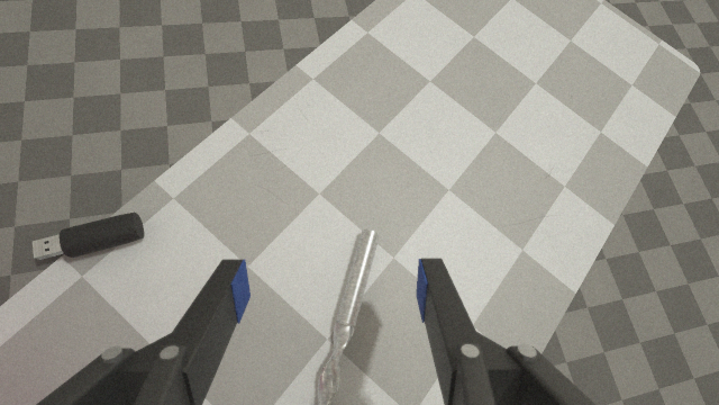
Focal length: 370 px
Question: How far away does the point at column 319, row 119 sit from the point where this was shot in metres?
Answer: 0.221

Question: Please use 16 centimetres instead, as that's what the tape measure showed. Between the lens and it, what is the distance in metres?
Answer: 0.16

